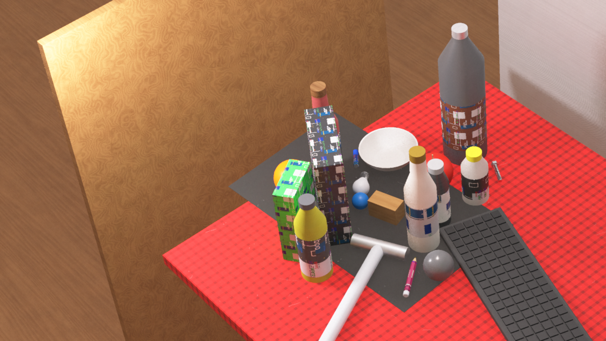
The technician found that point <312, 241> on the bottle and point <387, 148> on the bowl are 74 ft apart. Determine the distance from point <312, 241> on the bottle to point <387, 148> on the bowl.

About 1.3 ft, going by the photo. Is 74 ft a typo?

